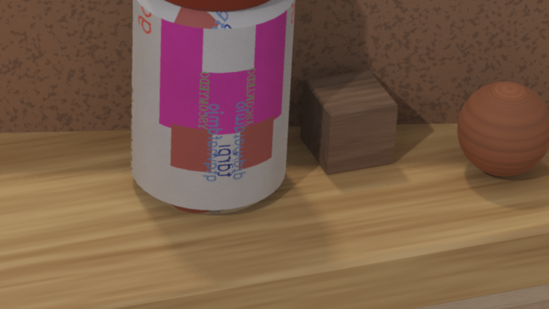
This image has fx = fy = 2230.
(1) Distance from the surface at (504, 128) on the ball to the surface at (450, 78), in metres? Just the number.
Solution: 0.056
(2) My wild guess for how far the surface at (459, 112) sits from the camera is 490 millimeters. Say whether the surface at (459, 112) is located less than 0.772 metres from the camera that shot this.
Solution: No
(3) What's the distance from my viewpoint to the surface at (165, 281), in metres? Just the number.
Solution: 0.867
